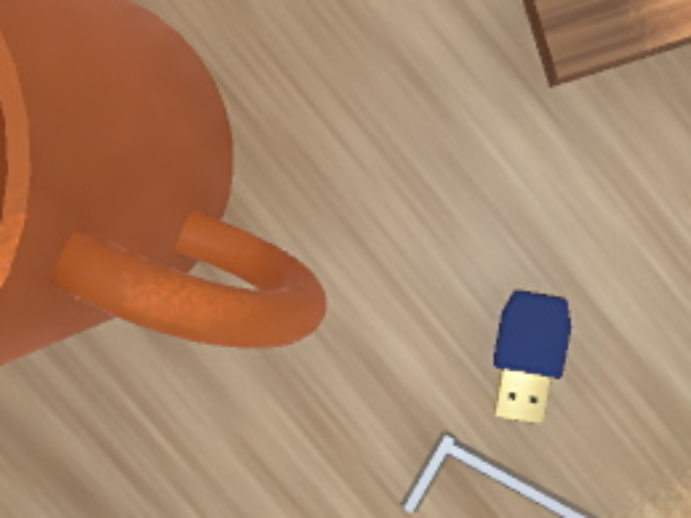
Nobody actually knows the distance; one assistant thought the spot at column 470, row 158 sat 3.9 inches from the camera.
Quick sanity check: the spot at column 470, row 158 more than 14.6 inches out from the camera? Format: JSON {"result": false}
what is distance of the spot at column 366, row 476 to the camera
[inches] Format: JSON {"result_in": 9.9}
